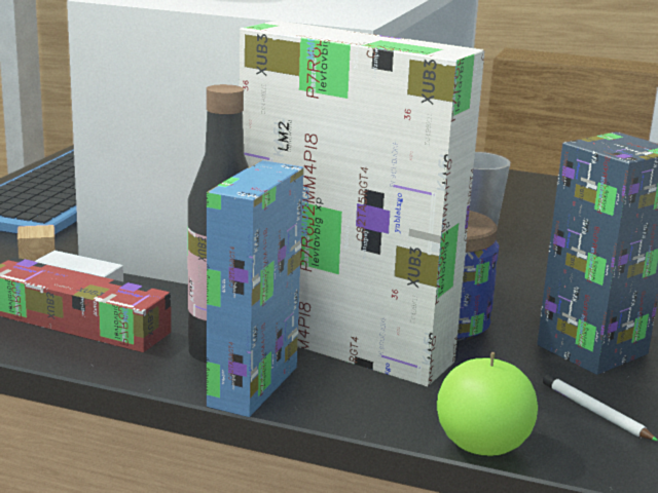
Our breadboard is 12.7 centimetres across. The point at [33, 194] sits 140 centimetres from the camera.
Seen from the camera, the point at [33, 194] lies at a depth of 140 centimetres.
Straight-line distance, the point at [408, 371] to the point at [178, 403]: 21.7 centimetres.
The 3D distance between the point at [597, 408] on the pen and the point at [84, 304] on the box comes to 49.9 centimetres.
